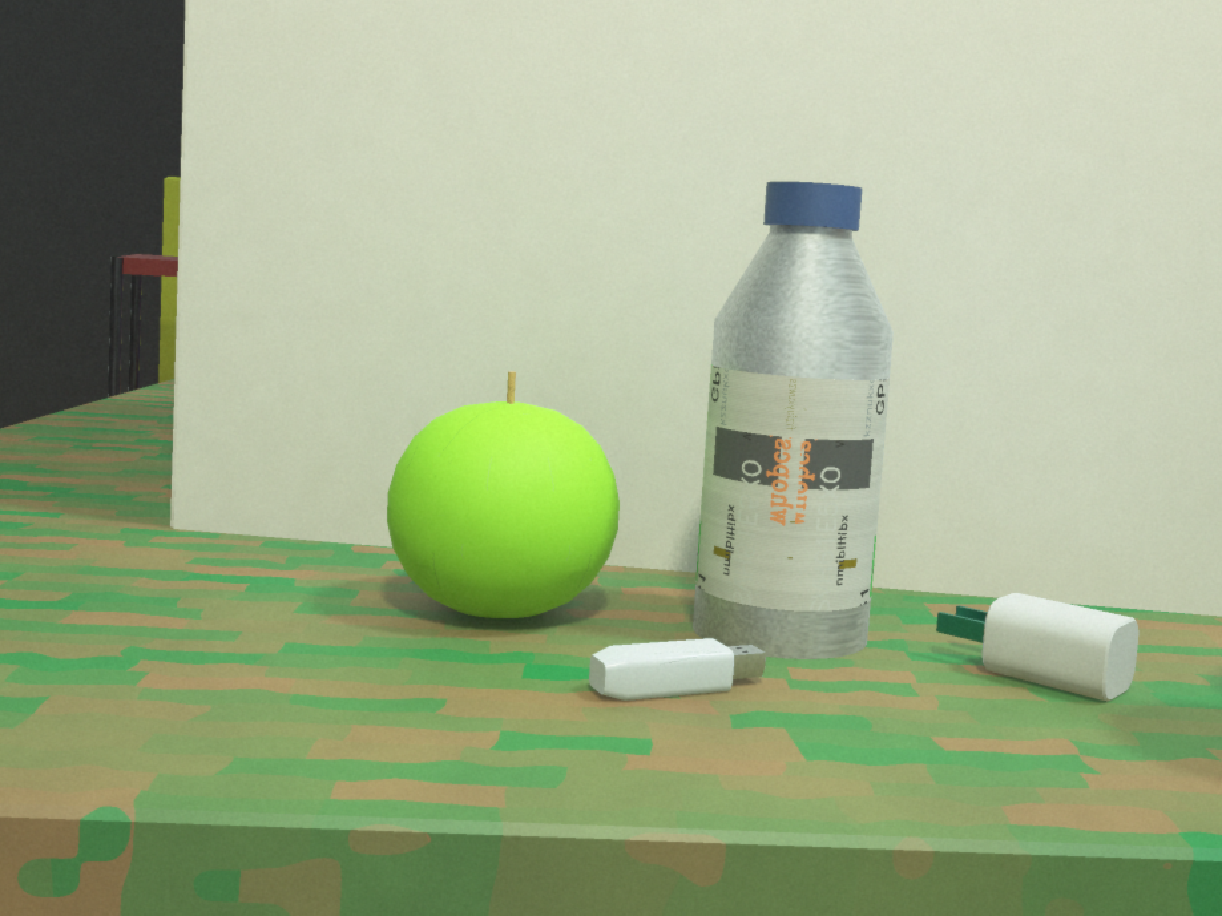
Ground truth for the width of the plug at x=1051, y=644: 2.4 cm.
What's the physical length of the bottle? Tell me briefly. The longest visible dimension of the bottle is 14.6 cm.
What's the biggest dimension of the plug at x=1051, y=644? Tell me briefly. The overall length of the plug at x=1051, y=644 works out to 5.9 cm.
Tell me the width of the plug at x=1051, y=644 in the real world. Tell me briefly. The physical width of the plug at x=1051, y=644 comes out to 2.4 cm.
